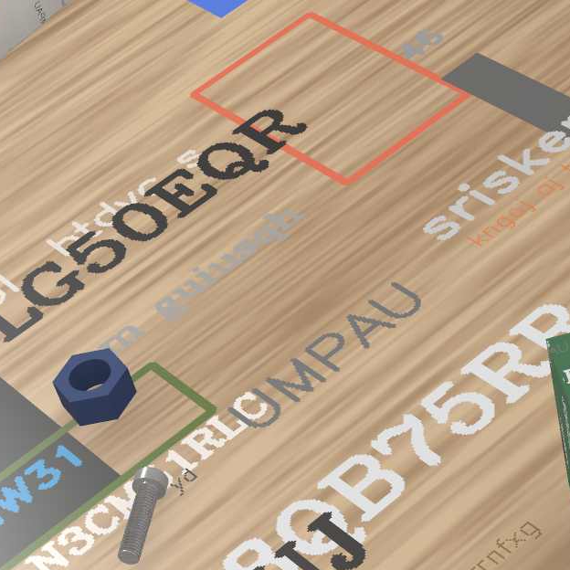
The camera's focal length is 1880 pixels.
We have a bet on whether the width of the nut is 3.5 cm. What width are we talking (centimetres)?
2.8
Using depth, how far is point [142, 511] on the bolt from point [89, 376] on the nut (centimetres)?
8.2
